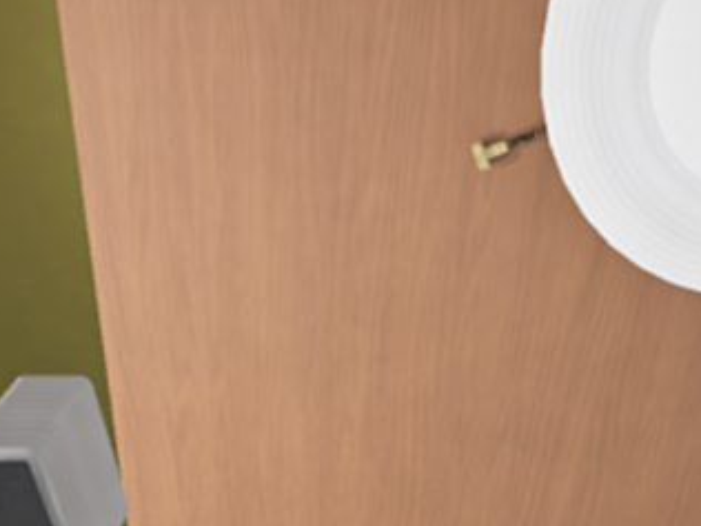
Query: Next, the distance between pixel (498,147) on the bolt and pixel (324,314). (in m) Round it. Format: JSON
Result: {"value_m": 0.14}
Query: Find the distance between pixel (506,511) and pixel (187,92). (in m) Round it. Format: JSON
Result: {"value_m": 0.32}
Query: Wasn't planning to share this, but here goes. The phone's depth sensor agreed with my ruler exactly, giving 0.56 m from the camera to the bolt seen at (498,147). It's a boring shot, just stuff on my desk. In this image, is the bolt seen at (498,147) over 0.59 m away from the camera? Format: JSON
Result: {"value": false}
